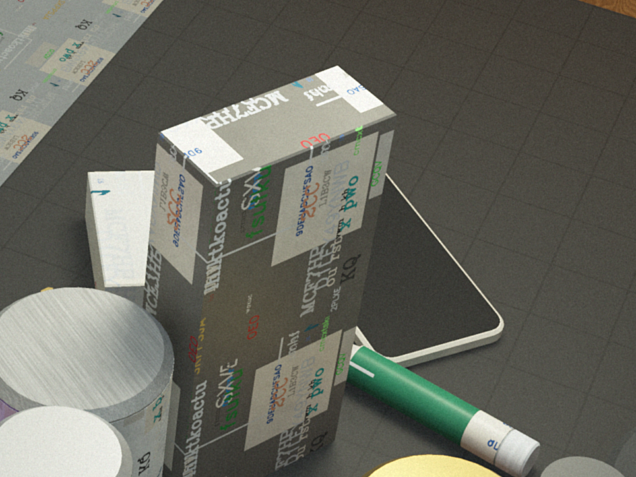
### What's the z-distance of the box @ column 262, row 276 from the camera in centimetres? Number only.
72.3

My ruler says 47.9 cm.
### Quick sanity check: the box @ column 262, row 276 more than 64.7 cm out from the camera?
nope

